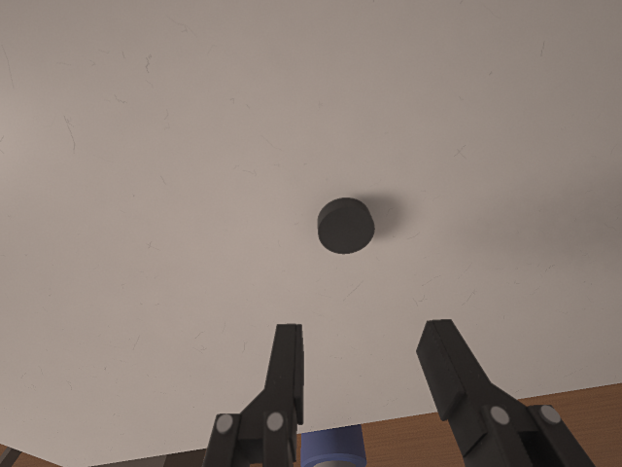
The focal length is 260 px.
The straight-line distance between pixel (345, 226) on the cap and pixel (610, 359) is 31.6 cm.
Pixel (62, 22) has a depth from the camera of 10.4 cm.
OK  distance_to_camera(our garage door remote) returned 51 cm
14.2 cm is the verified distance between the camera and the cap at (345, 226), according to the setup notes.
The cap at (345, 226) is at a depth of 14.2 cm.
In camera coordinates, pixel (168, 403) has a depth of 27.4 cm.
